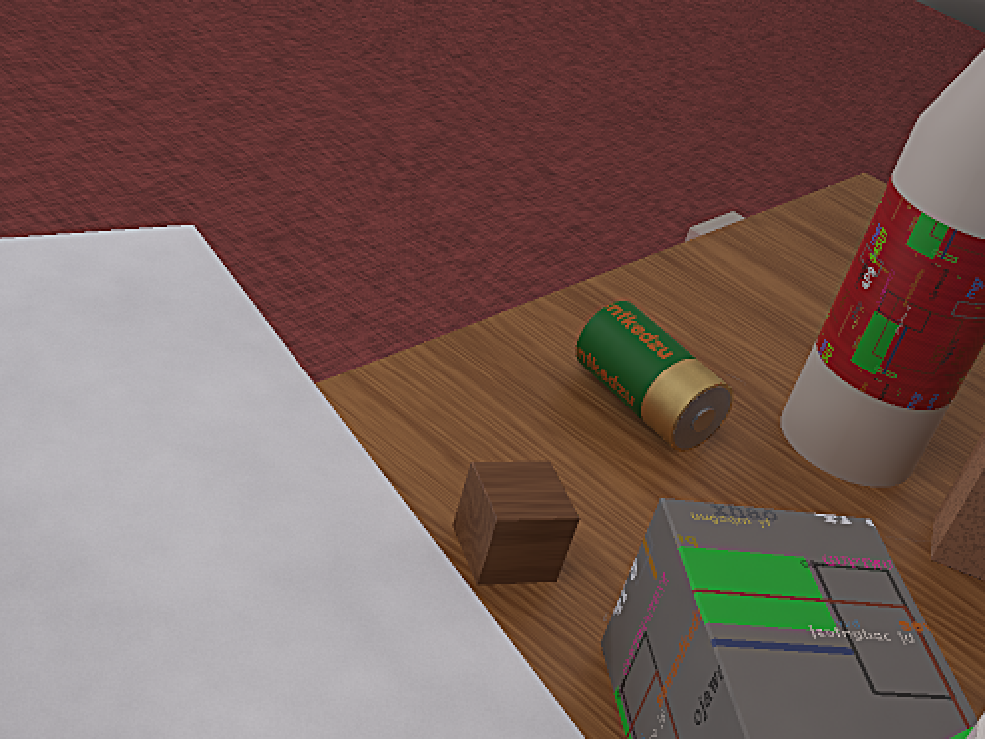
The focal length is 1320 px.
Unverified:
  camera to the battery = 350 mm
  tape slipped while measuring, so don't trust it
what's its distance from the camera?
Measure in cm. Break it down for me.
Physical size ≈ 3.2 cm
Edges: (625, 405), (680, 345)
Apparent size = √((680 − 625)² + (405 − 345)²) = 81 px
Distance = focal length × physical size / apparent size = 1320 × 3.2 / 81 = 52.1 cm
